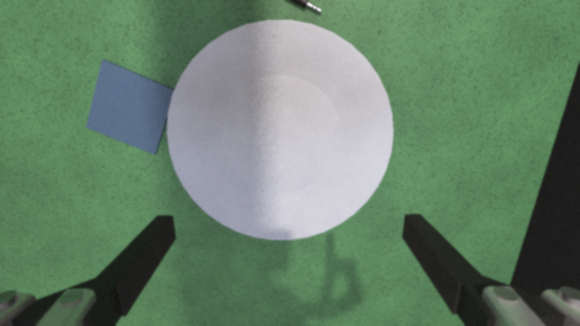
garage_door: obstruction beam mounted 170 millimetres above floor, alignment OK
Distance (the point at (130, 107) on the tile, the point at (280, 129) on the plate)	144 millimetres
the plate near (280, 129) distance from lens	298 millimetres
